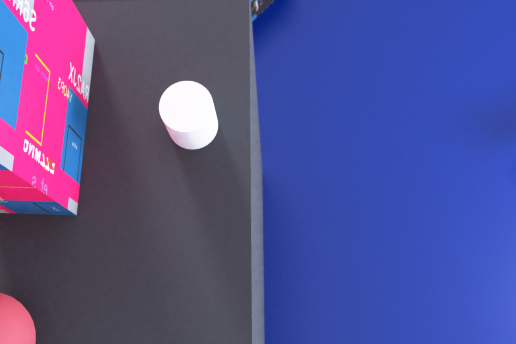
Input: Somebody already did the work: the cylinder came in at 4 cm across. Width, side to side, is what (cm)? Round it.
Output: 4 cm.
